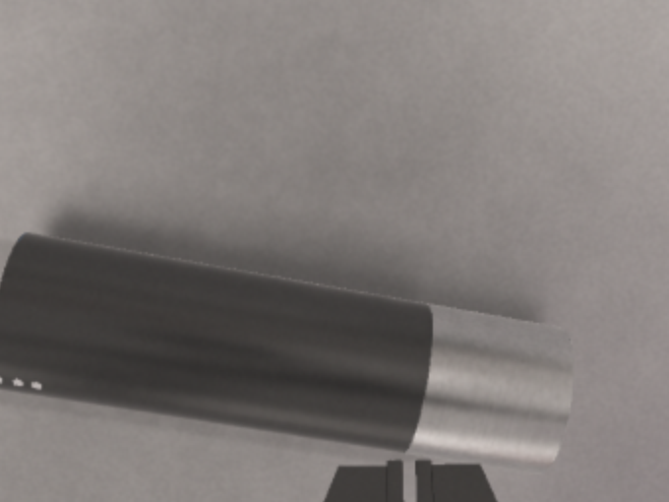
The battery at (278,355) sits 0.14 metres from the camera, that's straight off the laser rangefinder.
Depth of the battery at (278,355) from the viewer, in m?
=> 0.14
